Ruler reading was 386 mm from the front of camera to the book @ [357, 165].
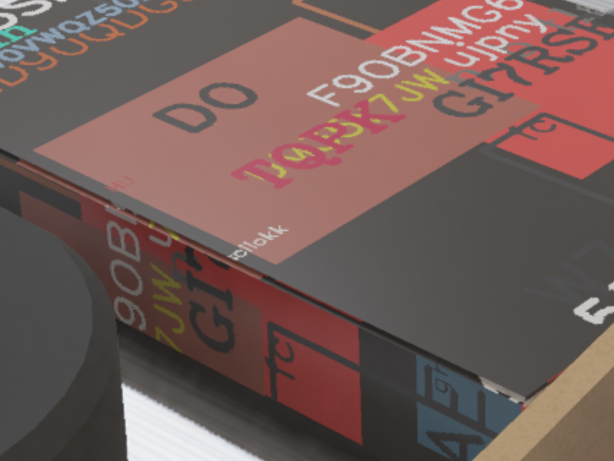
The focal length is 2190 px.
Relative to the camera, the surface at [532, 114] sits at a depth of 400 mm.
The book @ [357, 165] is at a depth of 386 mm.
